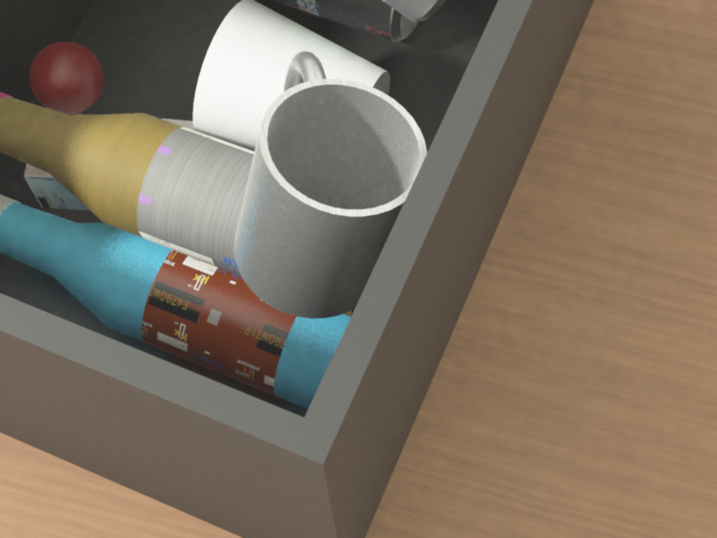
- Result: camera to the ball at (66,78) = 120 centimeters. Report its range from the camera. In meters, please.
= 1.2
